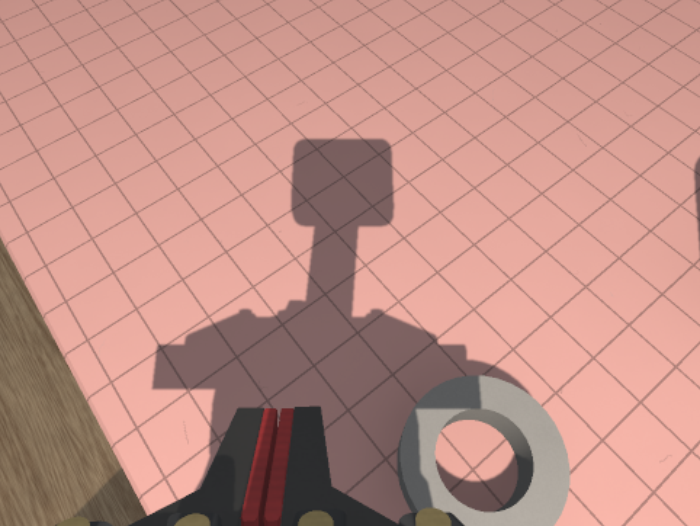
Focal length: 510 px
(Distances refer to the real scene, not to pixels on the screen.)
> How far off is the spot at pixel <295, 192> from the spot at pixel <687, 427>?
About 186 mm apart.
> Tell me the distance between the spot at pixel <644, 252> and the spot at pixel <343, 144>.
It's about 147 mm.
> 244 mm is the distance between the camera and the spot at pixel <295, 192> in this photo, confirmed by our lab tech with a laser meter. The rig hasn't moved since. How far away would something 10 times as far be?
That comes to 2440 mm.
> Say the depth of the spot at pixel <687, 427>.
Depth: 190 mm.
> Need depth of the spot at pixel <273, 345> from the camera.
That's 208 mm.
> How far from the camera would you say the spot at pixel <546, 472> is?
Depth: 166 mm.
